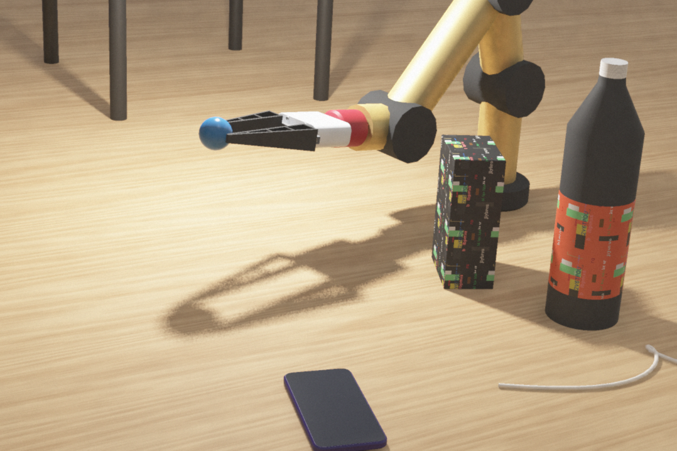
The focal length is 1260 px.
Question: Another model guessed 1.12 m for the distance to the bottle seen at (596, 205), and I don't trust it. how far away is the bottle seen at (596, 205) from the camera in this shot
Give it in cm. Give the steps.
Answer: Physical size ≈ 8.5 cm
Edges: (559, 188), (635, 199)
Apparent size = sqrt((635 - 559)^2 + (199 - 188)^2) = 77 px
Distance = focal length * physical size / apparent size = 1260 * 8.5 / 77 = 139.1 cm
